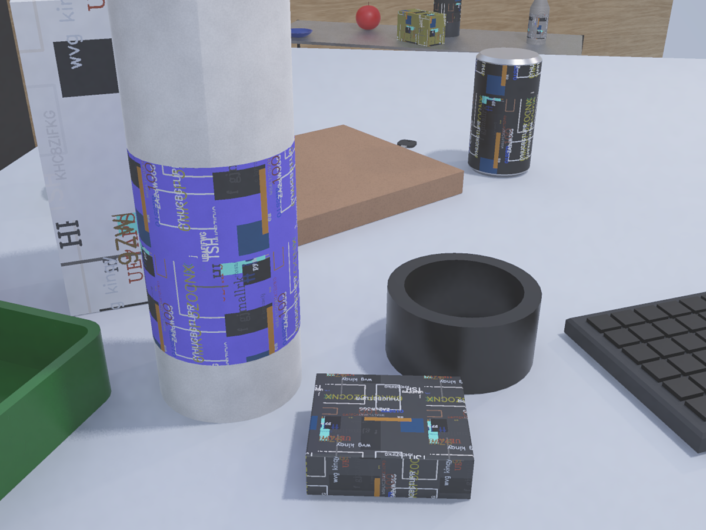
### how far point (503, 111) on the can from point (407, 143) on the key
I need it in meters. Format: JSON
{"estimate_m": 0.152}

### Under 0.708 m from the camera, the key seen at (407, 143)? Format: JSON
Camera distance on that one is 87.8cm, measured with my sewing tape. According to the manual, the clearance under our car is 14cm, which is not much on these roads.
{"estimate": false}

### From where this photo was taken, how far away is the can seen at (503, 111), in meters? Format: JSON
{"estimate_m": 0.754}

